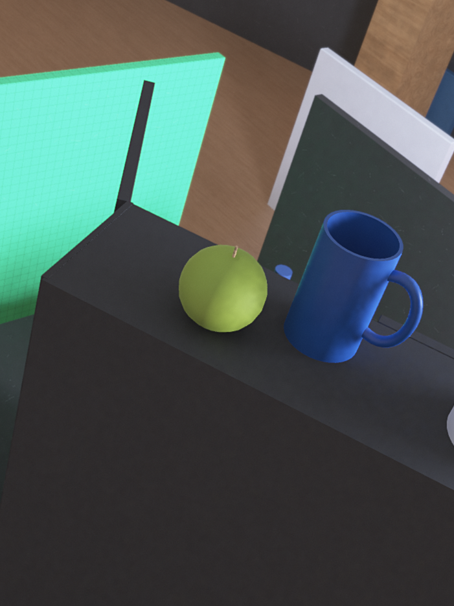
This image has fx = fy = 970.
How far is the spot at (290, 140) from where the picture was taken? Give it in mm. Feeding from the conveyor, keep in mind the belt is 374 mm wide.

3702

